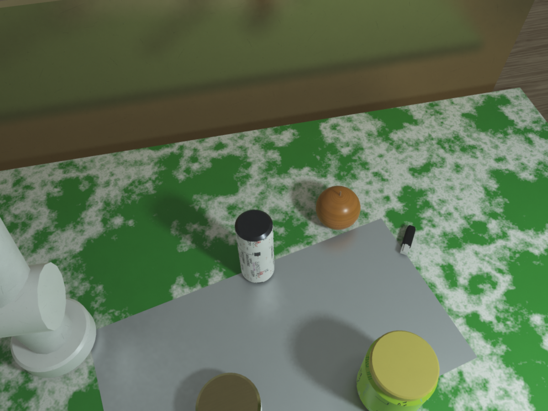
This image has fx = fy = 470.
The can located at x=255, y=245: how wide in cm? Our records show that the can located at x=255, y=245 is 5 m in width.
That 5 m doesn't fit this picture. I'd estimate 5 cm.
